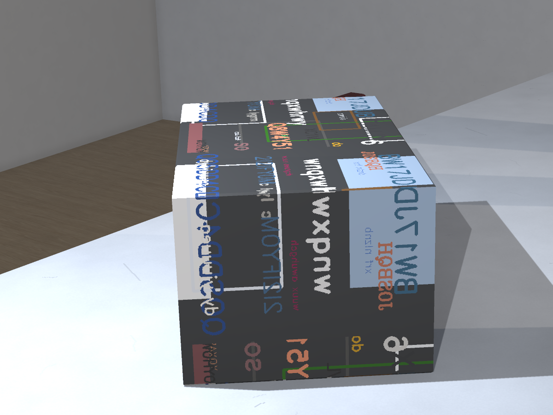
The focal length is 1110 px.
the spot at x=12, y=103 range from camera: 158.8 inches.
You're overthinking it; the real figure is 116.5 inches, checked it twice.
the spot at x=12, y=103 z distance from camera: 116.5 inches.
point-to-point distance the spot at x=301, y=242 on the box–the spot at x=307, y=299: 0.6 inches.
